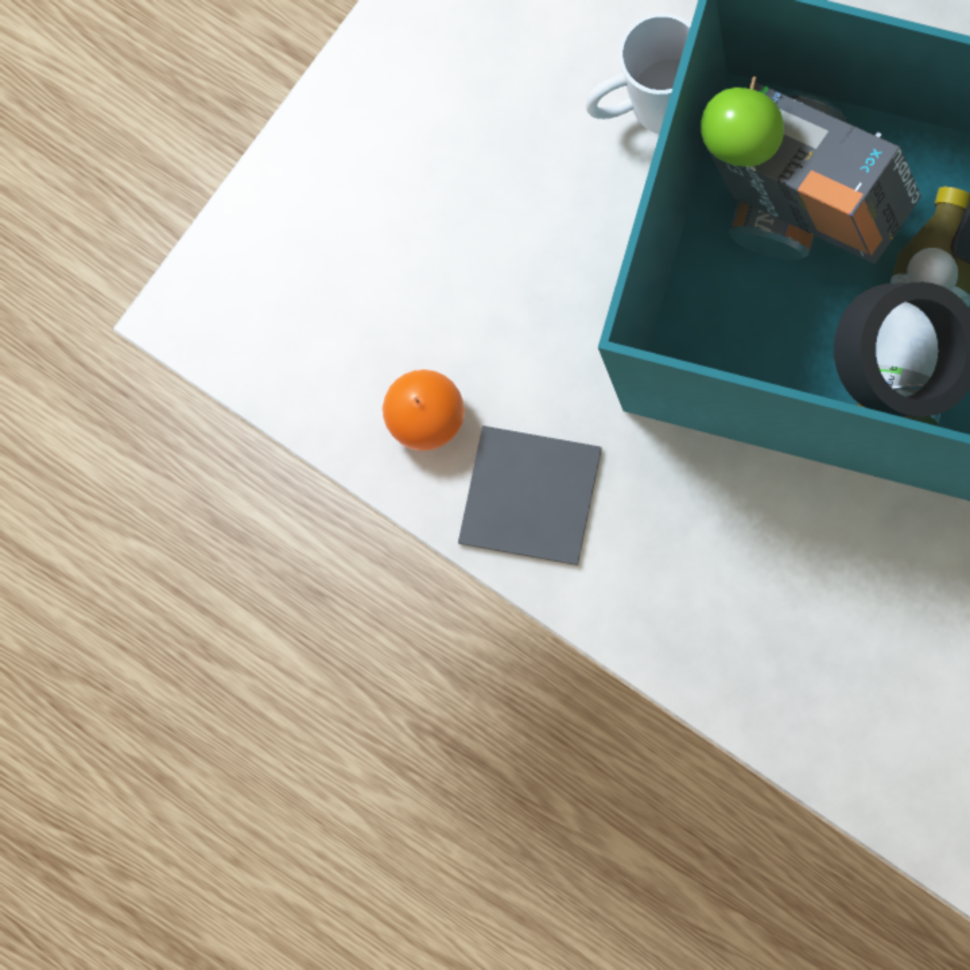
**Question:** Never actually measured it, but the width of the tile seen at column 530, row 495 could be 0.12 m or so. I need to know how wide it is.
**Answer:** roughly 0.1 m

